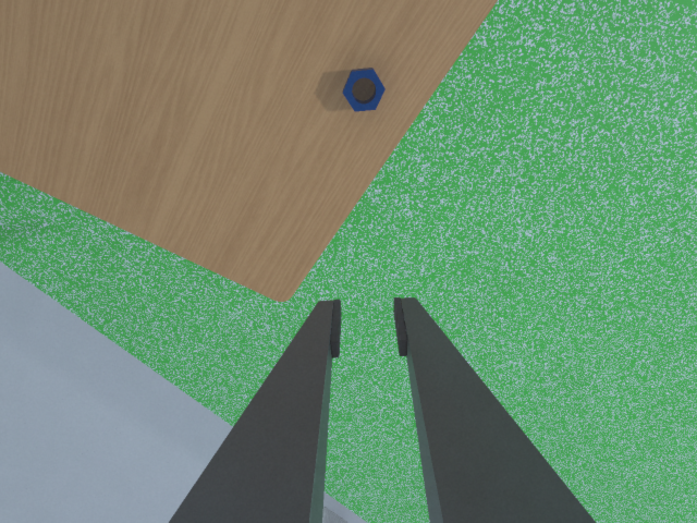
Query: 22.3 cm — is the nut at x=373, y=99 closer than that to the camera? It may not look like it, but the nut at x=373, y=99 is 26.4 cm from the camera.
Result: no
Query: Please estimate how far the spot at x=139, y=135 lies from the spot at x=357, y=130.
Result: approximately 16.7 cm
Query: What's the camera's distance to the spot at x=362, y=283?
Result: approximately 36.7 cm
